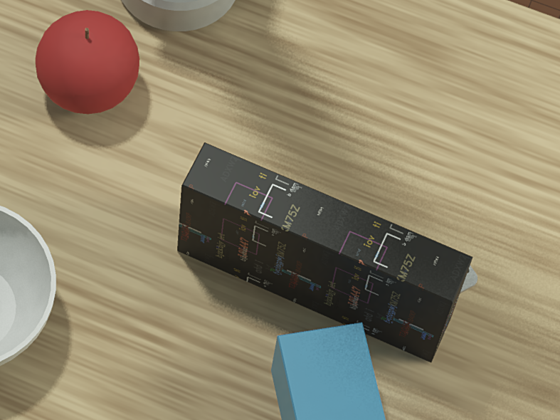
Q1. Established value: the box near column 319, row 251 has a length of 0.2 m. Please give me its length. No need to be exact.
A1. The overall length of the box near column 319, row 251 works out to 0.2 m.

